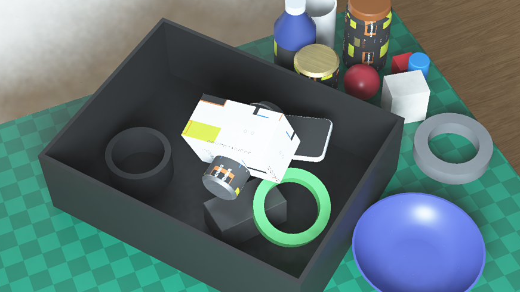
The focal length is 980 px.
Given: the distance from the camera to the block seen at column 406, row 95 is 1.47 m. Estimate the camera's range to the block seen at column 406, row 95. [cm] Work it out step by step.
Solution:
Depth ≈ 147.0 cm (given)
No estimate is needed, so the answer is 147.0 cm.
